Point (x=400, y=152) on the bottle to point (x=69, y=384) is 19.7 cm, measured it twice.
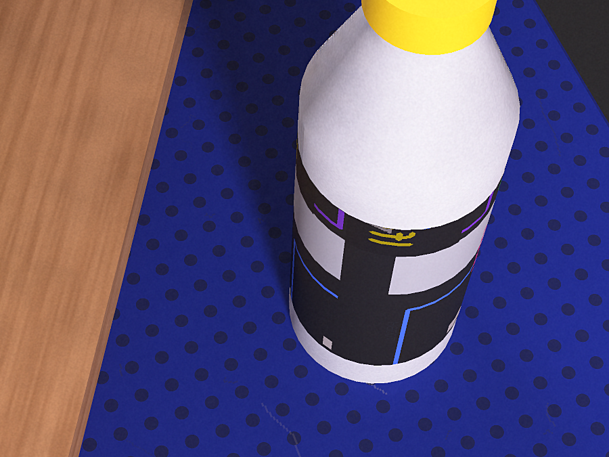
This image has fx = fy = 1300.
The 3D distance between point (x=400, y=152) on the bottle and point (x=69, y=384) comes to 19.7 cm.
